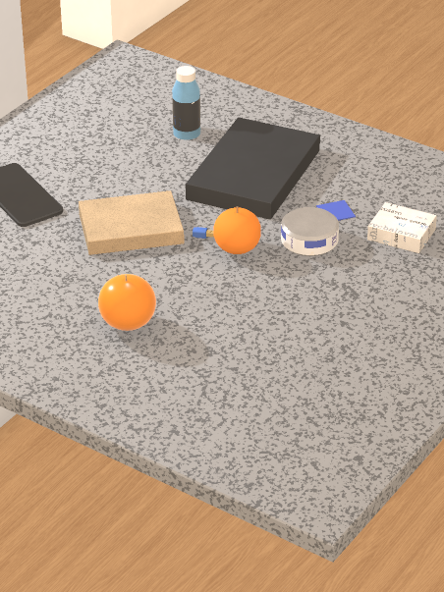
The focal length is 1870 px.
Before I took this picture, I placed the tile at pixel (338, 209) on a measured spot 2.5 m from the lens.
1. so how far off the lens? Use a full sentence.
The range from the camera to the tile at pixel (338, 209) is 2.5 m.
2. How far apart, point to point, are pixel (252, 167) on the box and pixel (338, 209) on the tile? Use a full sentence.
The direct distance between pixel (252, 167) on the box and pixel (338, 209) on the tile works out to 0.13 m.
